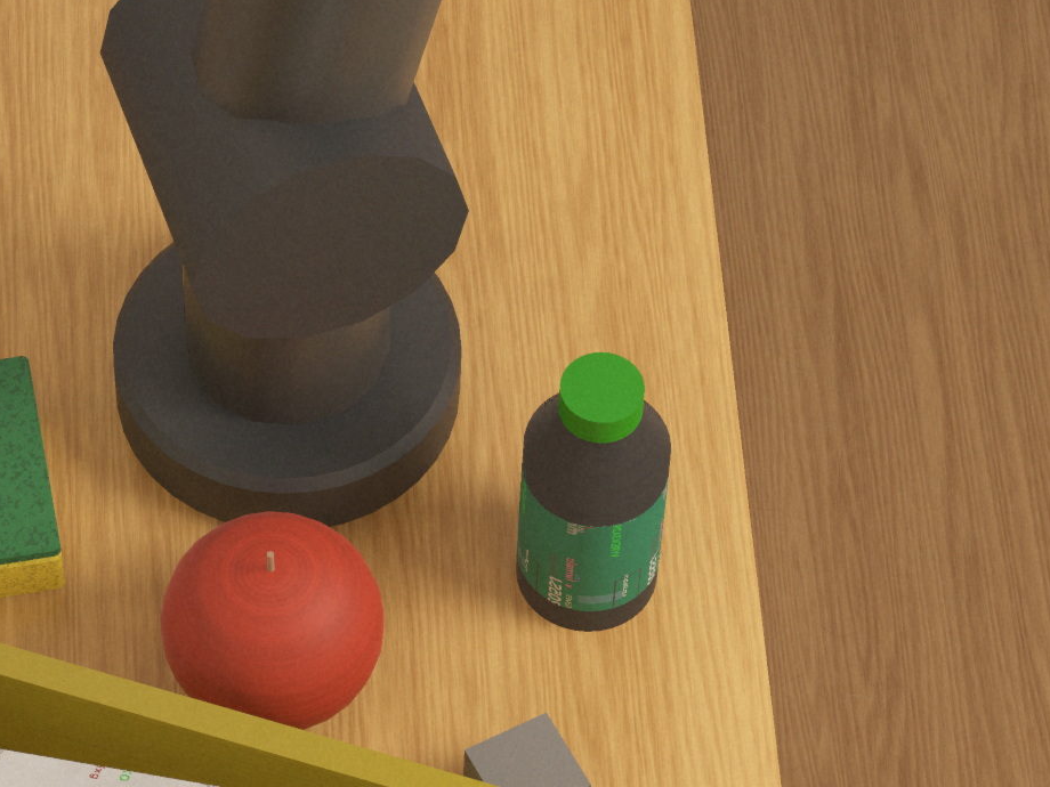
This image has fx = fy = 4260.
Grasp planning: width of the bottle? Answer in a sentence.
It measures about 0.05 m.
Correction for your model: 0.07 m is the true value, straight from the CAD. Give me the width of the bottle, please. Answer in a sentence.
The stated value is 0.07 m.
